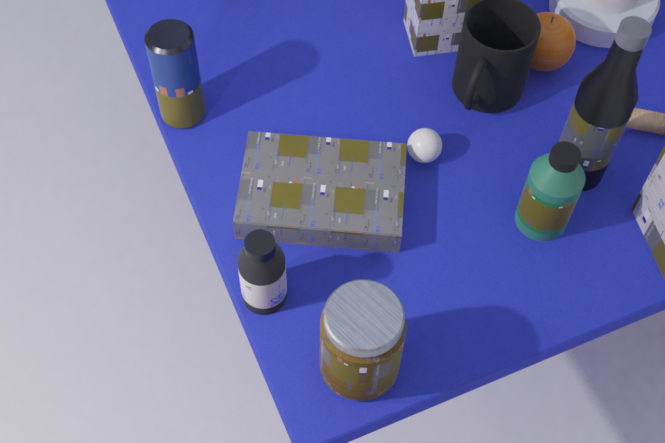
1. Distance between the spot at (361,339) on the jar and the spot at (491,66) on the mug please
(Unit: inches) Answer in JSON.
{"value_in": 15.3}
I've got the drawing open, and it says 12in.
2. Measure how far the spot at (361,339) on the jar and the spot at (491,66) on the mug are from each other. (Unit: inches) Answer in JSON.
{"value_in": 12}
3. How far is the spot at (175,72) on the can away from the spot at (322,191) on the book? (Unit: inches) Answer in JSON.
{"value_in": 6.3}
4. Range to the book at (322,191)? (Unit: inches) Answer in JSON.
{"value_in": 30.5}
